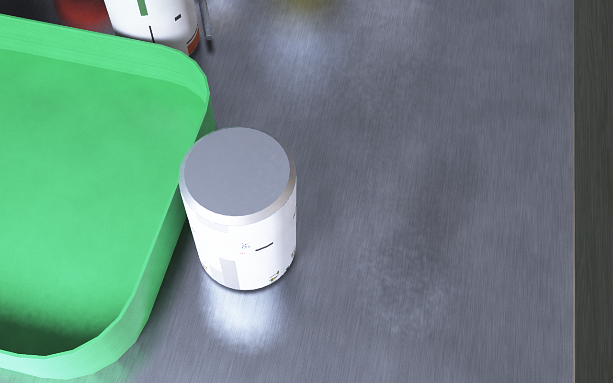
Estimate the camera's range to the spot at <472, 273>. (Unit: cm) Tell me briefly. Looks like 50.4cm.
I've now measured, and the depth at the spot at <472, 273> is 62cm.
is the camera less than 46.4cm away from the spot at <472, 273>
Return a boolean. False
